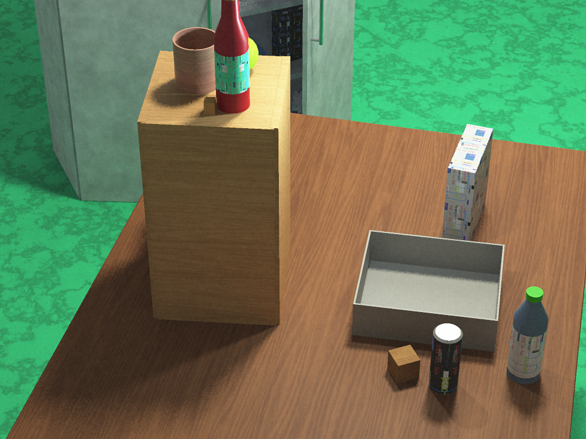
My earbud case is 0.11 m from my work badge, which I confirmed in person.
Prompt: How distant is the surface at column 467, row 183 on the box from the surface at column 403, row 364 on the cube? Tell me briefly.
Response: Looks like 0.44 m.

